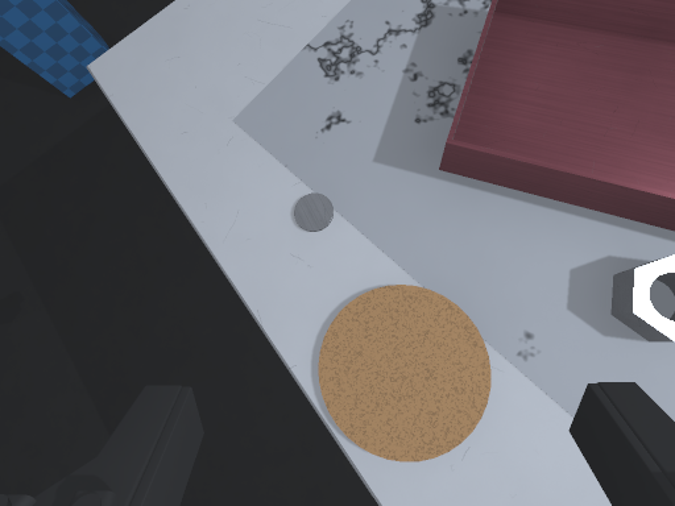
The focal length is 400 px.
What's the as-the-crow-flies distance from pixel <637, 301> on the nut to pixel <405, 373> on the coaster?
approx. 12.2 centimetres
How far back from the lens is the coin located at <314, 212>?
approx. 25 centimetres
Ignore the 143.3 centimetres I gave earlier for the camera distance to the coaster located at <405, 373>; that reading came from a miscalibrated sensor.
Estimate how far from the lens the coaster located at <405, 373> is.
approx. 22 centimetres
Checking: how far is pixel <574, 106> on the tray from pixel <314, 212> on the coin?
approx. 17.1 centimetres
